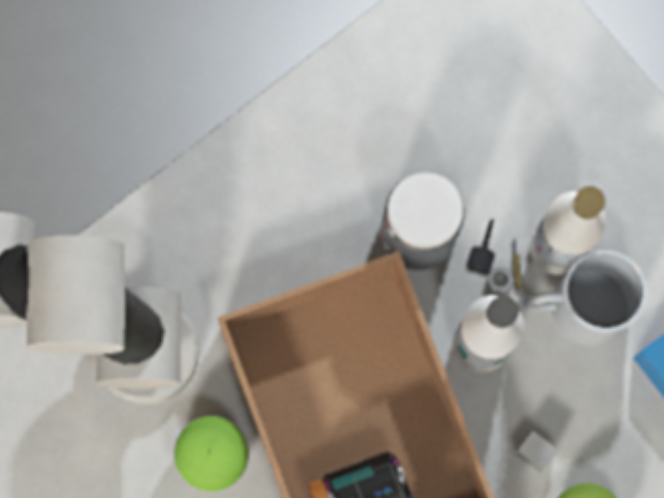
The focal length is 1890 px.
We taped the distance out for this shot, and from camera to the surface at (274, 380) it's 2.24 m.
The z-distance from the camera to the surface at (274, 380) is 2.24 m.
